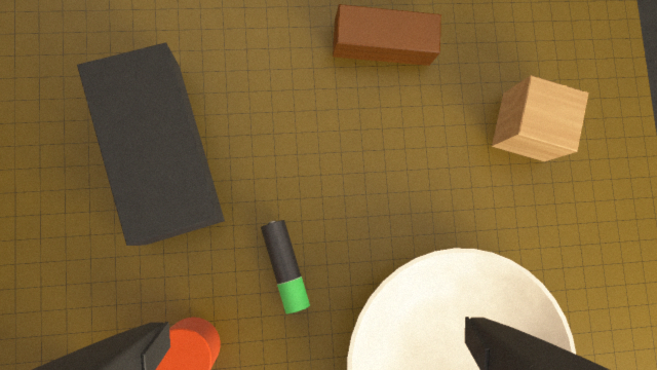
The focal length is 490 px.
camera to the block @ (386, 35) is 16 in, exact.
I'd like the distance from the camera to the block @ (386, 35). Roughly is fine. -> 16 in
